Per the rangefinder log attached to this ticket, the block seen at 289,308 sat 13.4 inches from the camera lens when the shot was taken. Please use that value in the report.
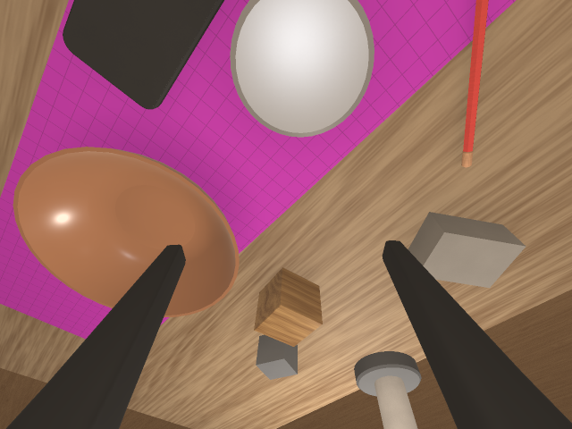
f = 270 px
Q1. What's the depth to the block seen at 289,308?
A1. 13.4 inches.

